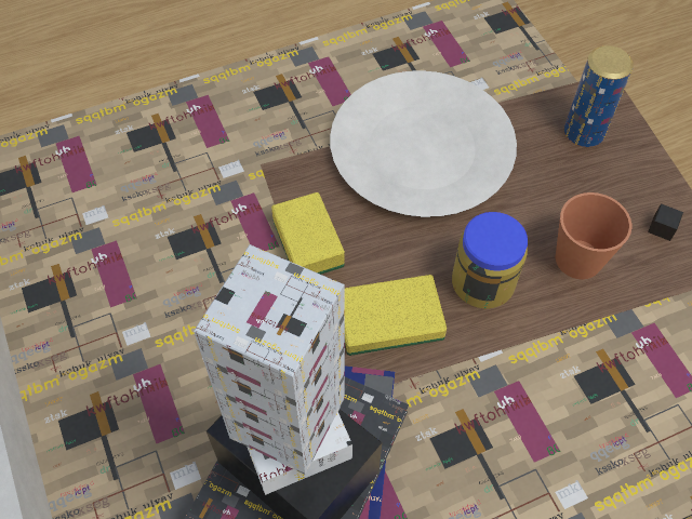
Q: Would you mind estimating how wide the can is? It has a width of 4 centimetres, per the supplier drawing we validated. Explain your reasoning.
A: Real size = 4.0 cm (given)
Answer: 4.0 cm
